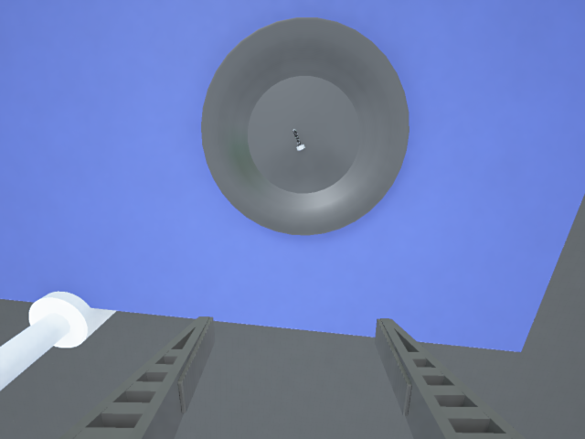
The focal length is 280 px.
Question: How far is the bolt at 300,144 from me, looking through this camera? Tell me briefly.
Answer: Close to 33 centimeters.

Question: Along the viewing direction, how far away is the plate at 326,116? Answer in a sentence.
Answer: I'd estimate 32 centimeters.

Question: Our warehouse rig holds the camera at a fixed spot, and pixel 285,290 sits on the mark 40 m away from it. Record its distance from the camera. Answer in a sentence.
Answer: I think there's been a mix-up: it looks like 40 centimeters, not 40 m.

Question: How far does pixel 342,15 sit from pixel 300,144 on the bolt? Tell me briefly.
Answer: About 14 centimeters.

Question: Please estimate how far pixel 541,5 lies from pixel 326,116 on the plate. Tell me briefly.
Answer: About 24 centimeters apart.

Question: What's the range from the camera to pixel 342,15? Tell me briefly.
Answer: Roughly 30 centimeters from the viewpoint.

